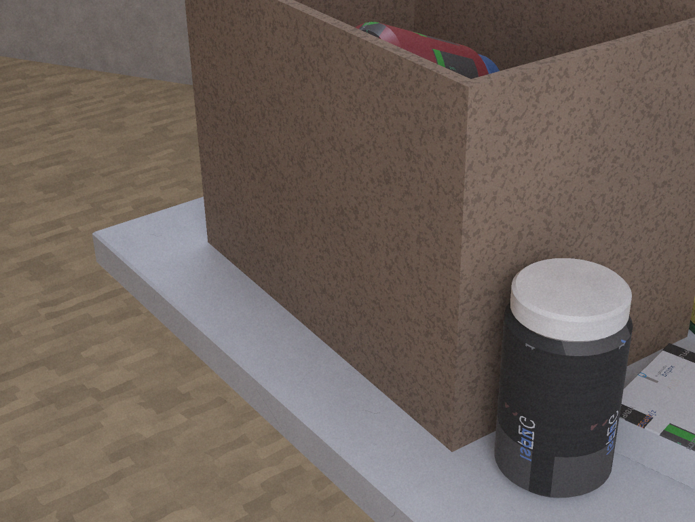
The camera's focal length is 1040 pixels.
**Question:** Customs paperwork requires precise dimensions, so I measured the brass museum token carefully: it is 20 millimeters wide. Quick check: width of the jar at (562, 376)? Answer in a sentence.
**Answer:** It measures about 63 millimeters.

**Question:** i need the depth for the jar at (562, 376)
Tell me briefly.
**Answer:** Close to 515 millimeters.

